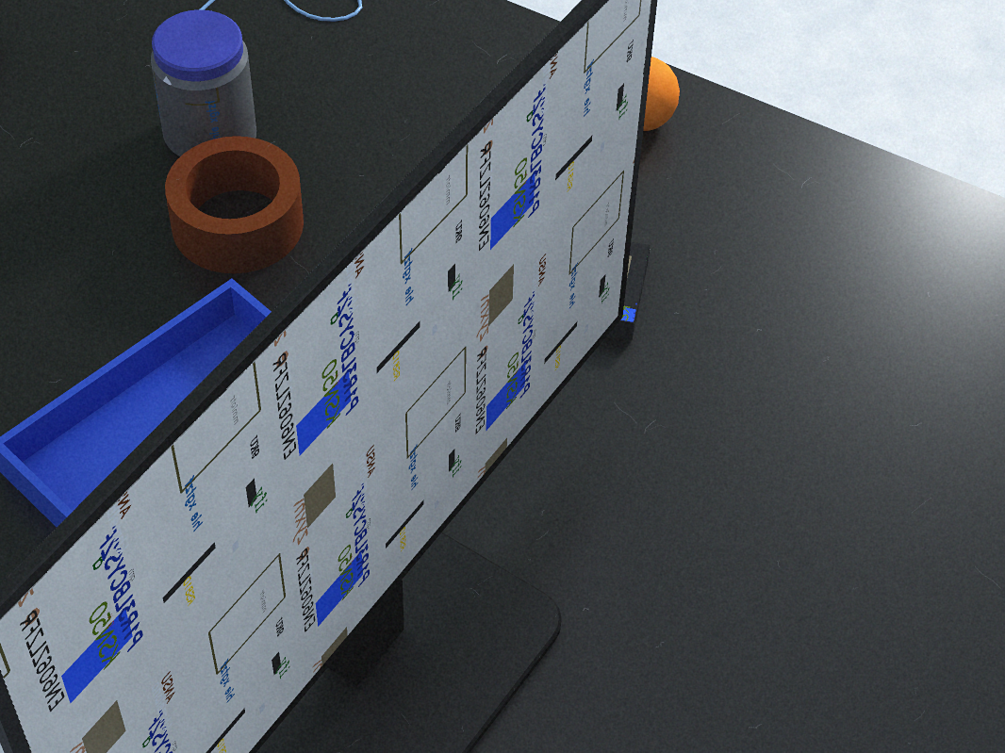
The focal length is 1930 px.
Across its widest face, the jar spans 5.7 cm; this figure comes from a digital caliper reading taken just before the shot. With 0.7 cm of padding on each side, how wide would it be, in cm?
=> Going by the figure you gave, it's 7.1 cm.
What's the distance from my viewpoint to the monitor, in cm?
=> The depth is 82.3 cm.
